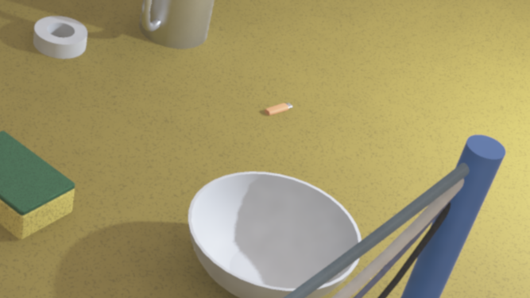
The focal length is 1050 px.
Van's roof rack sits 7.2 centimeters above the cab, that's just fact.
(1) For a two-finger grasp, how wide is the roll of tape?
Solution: 5.9 centimeters
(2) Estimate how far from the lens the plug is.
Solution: 119.2 centimeters
